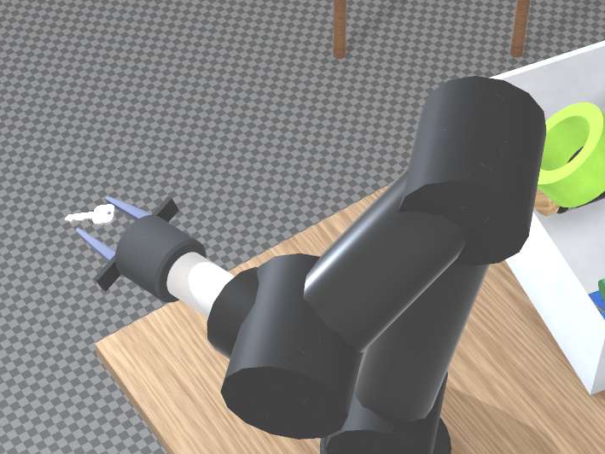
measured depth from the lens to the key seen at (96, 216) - 1.47 m
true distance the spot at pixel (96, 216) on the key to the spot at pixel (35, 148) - 1.81 m
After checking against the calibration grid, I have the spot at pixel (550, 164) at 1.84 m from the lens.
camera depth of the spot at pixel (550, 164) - 1.84 m
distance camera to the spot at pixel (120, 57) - 3.4 m
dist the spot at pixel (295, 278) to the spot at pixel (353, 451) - 0.35 m
